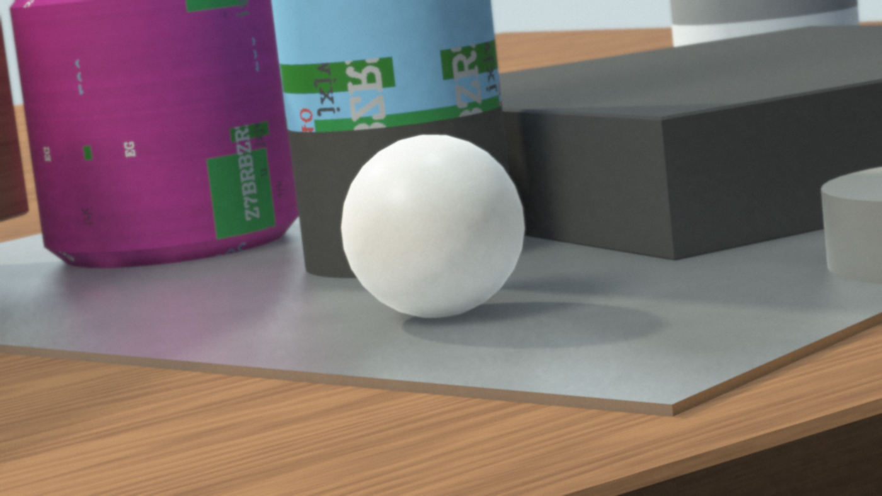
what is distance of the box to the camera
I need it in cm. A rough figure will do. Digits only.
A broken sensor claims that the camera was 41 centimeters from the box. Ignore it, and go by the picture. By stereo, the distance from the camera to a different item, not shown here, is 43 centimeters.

51

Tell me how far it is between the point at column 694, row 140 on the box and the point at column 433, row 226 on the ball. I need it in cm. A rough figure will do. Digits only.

9

